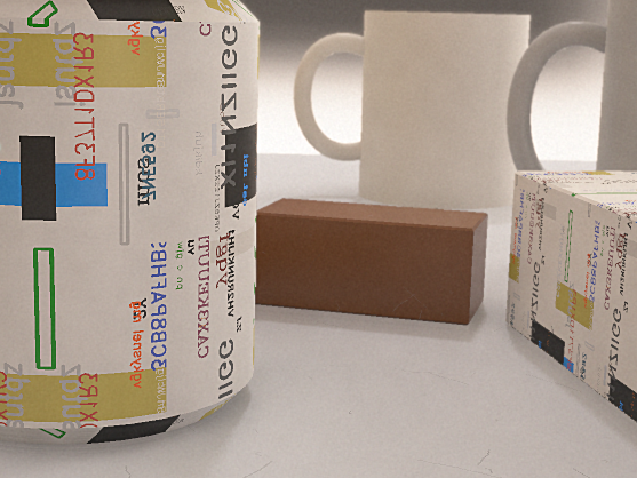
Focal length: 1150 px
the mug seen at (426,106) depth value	58 centimeters
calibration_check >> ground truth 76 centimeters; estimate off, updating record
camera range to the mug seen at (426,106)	76 centimeters
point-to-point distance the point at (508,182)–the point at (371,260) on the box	32 centimeters
